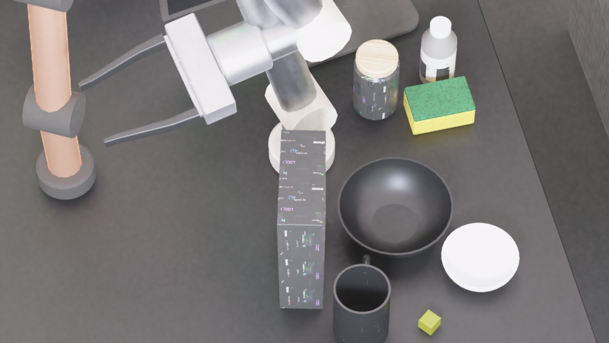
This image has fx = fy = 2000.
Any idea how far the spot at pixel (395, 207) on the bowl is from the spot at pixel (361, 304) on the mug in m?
0.16 m
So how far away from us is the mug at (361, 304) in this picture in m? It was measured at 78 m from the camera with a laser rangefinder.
Roughly 2.73 m. The 78 m figure must have the wrong number or unit.
